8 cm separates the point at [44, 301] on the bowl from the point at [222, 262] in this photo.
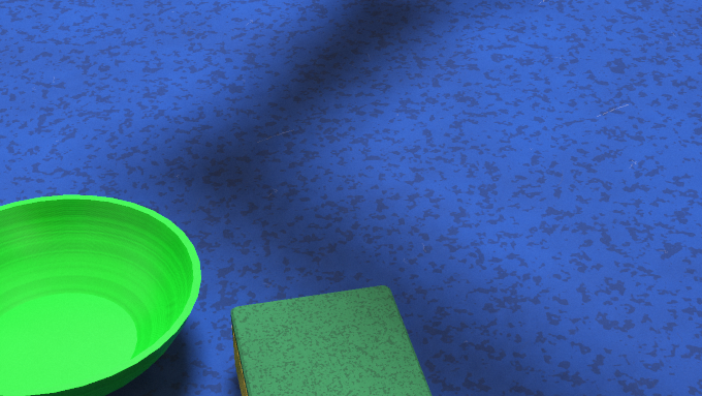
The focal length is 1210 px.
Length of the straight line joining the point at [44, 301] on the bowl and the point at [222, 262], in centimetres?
8 cm
